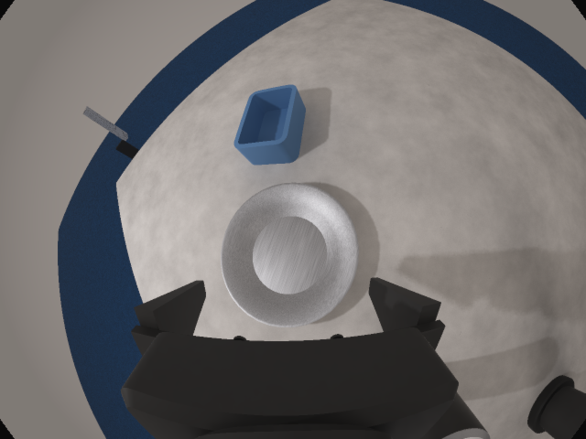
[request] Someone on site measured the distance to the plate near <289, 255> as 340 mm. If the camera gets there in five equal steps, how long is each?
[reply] 68 mm
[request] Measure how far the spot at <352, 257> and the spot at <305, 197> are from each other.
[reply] 118 mm
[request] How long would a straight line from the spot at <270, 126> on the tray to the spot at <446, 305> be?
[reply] 454 mm
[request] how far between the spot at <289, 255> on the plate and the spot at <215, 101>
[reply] 489 mm
